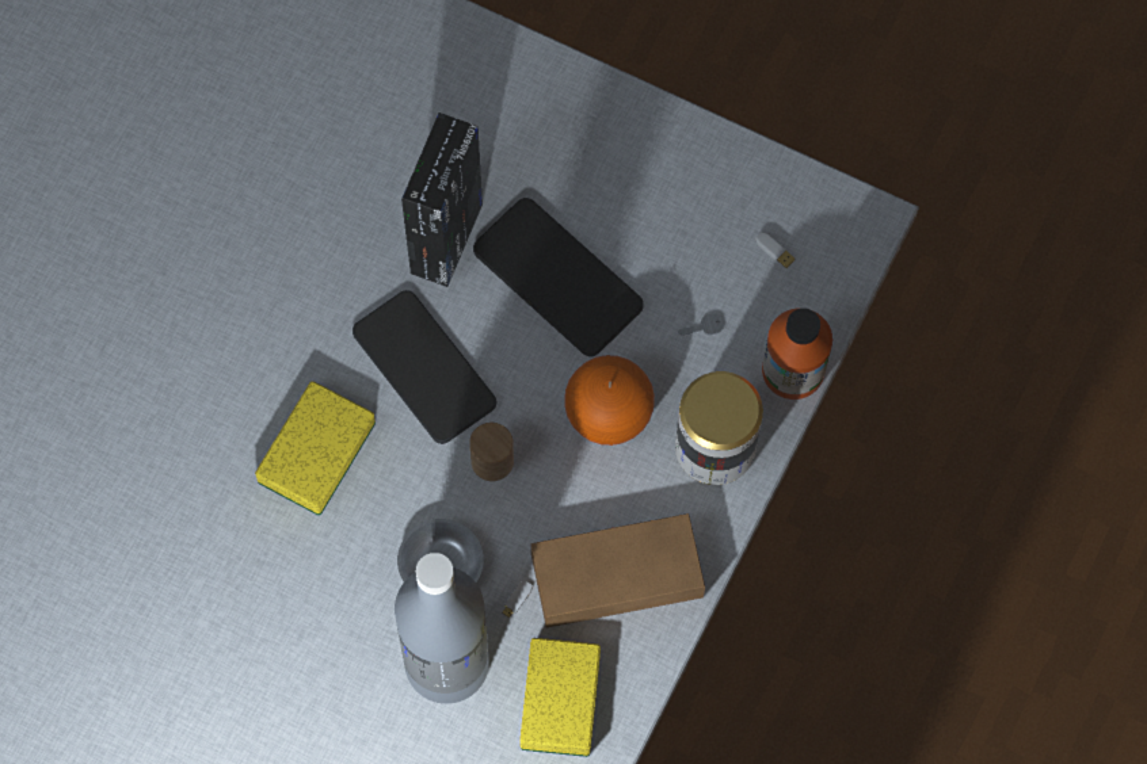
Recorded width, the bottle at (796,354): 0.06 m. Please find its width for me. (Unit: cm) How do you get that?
True span ≈ 6.0 cm (from the question)
Answer: 6.0 cm
